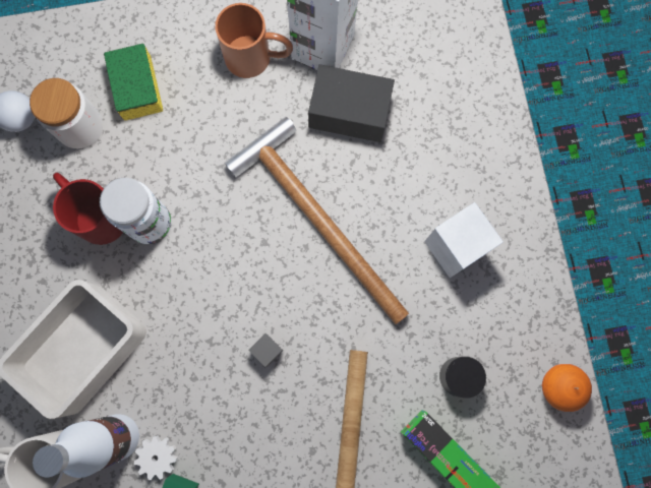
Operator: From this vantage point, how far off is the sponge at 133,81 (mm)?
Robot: 941 millimetres
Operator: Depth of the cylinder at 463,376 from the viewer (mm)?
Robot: 868 millimetres
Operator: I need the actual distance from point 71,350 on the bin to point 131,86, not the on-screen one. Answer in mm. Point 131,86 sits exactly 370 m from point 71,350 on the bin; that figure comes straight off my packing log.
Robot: I think there's been a mix-up: it looks like 373 millimetres, not 370 m.
